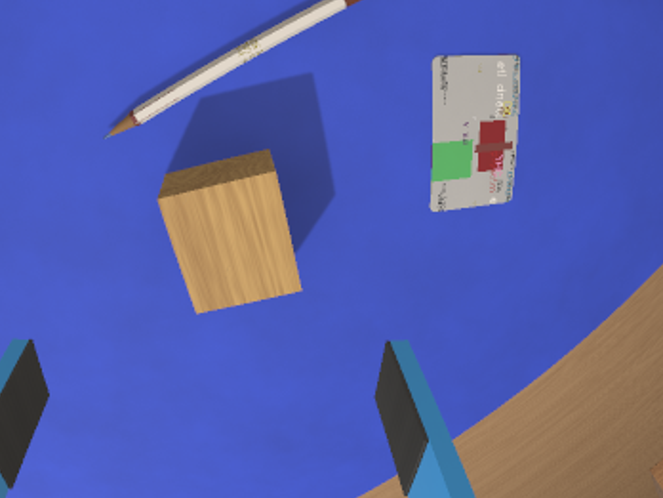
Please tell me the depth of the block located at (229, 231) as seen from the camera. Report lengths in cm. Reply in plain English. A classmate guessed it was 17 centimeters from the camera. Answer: The block located at (229, 231) sits about 21.8 centimeters away.
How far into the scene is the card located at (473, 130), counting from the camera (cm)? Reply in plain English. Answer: That's 25.5 centimeters.
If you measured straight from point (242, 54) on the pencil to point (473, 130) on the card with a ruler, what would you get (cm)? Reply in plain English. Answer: Around 12.9 centimeters.
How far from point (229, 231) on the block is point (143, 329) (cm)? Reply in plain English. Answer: Close to 10.2 centimeters.
